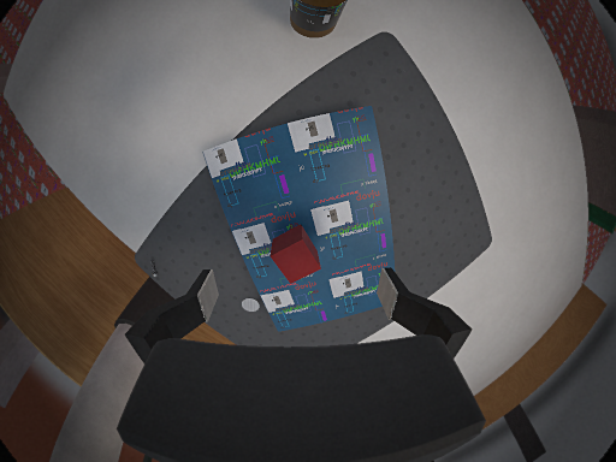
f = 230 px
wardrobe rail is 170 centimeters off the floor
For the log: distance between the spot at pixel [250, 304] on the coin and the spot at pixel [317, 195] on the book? 15.6 centimeters
